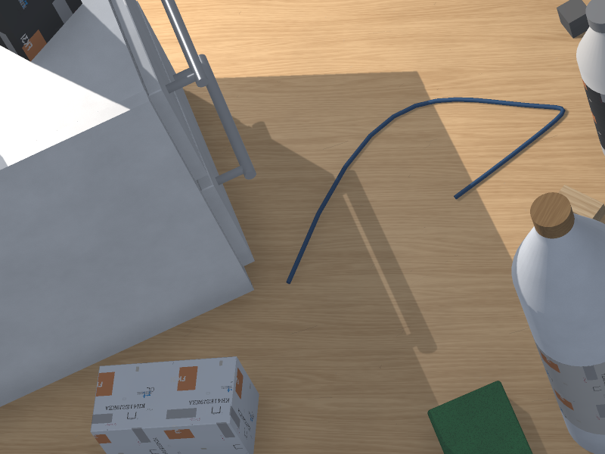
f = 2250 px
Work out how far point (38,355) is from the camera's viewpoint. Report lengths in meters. 2.02
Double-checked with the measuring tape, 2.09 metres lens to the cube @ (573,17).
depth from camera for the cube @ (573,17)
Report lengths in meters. 2.09
